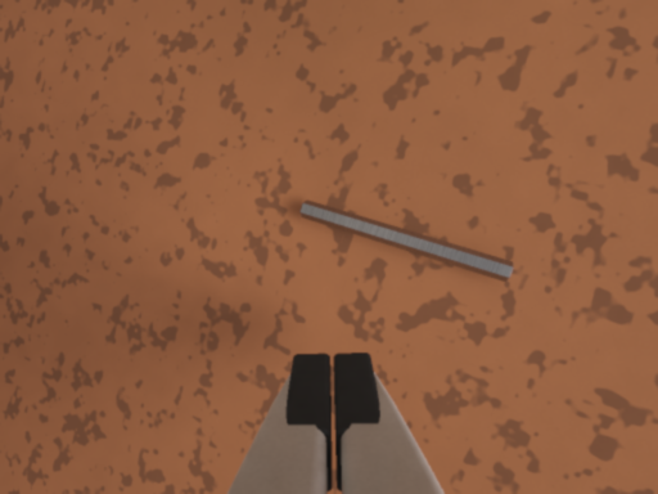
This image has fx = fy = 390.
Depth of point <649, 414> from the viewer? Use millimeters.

roughly 92 millimetres

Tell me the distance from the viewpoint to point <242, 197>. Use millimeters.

roughly 125 millimetres

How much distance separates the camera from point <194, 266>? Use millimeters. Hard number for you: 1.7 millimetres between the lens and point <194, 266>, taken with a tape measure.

Roughly 130 millimetres. The 1.7 millimetres figure must have the wrong number or unit.

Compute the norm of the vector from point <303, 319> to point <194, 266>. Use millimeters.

roughly 42 millimetres

